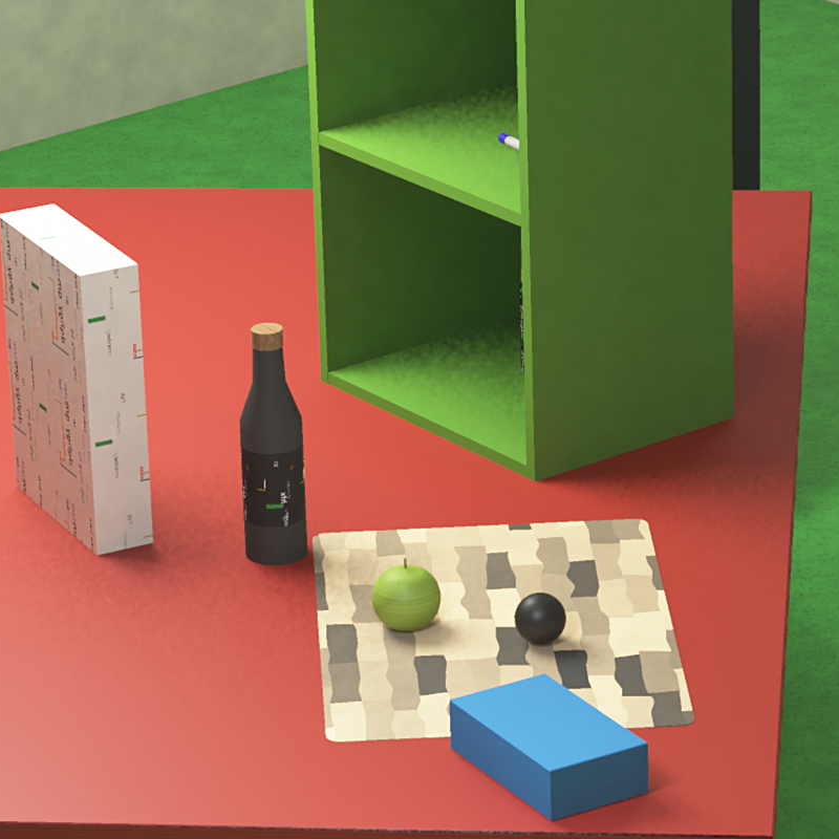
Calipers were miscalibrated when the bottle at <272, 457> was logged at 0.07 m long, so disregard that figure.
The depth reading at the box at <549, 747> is 3.97 m.
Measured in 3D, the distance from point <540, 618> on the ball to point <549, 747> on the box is 0.3 m.
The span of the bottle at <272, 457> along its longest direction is 0.24 m.
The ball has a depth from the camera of 4.25 m.
